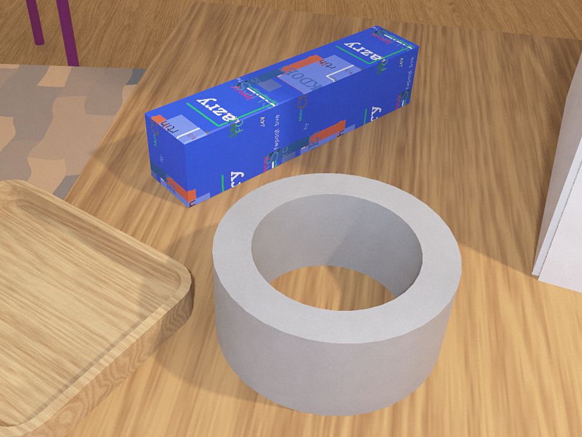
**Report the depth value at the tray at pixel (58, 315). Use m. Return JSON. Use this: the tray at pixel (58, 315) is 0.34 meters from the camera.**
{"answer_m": 0.34}

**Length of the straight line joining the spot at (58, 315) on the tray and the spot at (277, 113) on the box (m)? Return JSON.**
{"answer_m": 0.17}

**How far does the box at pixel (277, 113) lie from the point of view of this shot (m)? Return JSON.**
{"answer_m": 0.418}

